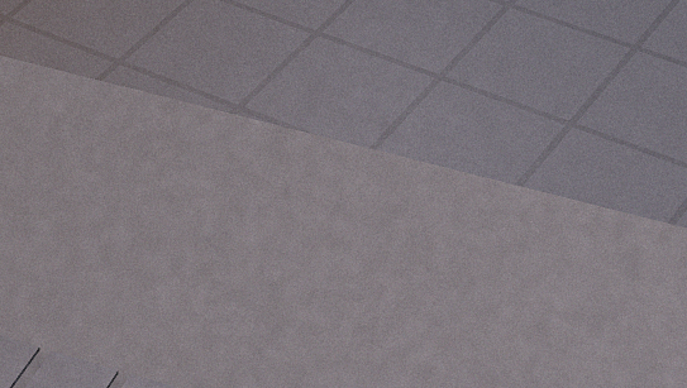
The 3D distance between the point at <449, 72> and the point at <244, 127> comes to 6.5 cm.
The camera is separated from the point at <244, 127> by 51.7 cm.
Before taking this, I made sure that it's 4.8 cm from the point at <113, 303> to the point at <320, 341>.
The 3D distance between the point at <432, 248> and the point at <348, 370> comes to 4.4 cm.
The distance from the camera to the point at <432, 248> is 48.8 cm.
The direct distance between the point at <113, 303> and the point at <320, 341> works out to 4.8 cm.
